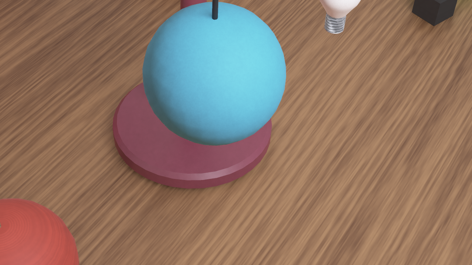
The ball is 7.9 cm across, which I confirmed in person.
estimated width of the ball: 7.9 cm
